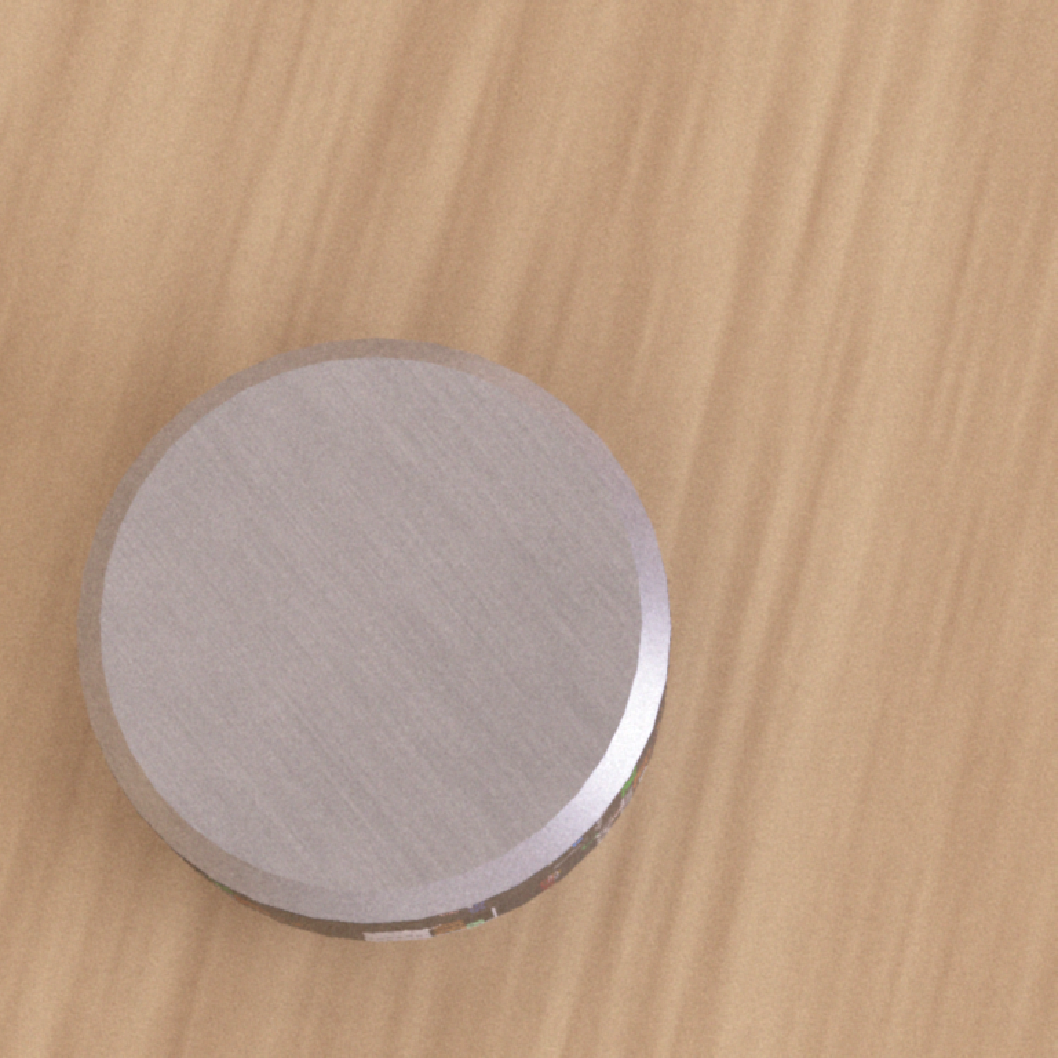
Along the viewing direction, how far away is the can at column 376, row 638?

Roughly 47 cm

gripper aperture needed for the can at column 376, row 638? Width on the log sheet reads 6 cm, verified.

6 cm

